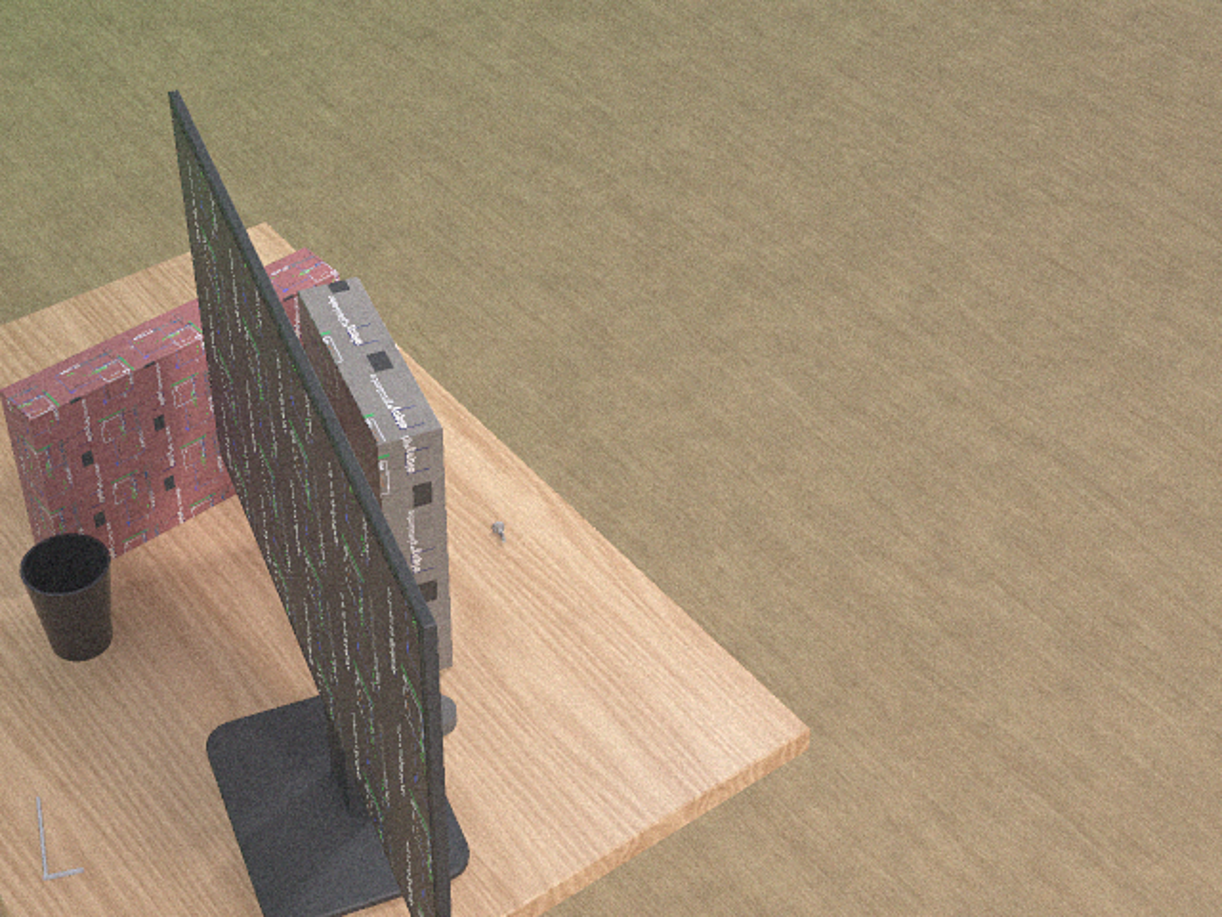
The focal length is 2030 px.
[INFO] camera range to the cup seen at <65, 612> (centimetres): 172
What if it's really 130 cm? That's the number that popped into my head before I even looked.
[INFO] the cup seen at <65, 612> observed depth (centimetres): 172
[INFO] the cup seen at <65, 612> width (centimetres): 6
